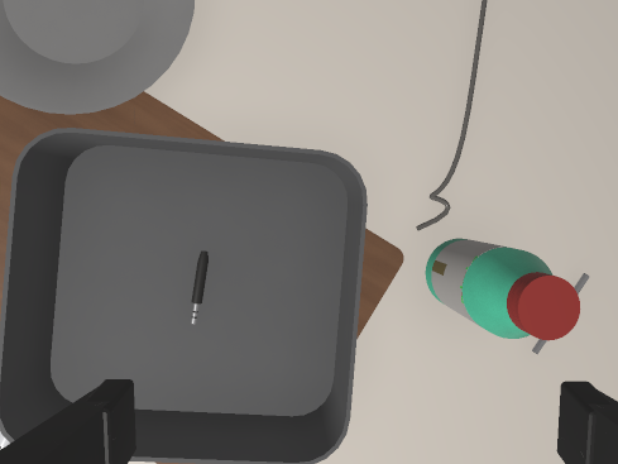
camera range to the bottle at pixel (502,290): 27.5 centimeters
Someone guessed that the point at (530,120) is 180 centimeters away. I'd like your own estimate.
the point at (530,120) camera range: 38.2 centimeters
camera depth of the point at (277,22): 36.9 centimeters
